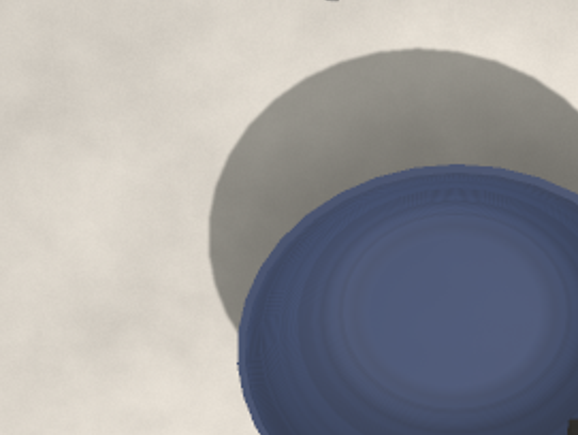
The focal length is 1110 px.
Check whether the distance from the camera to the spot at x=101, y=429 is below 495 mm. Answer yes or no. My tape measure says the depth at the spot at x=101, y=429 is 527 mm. no
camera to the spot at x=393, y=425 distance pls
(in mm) about 493 mm
